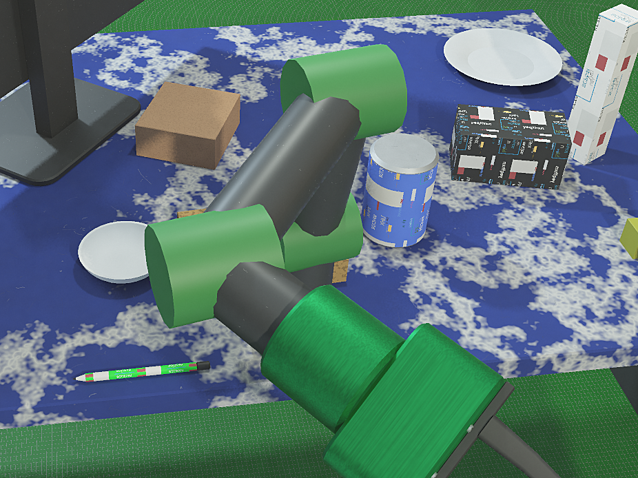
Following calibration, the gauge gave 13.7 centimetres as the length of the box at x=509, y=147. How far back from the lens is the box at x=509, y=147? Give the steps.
Physical size = 13.7 cm (your figure)
Endpoints: (450, 141), (569, 152)
Size in the image = √((569 − 450)² + (152 − 141)²) = 120 px
Focal length ≈ 950 px
Distance = focal length × physical size ÷ size in the image = 950 × 13.7 ÷ 120 = 108.5 cm
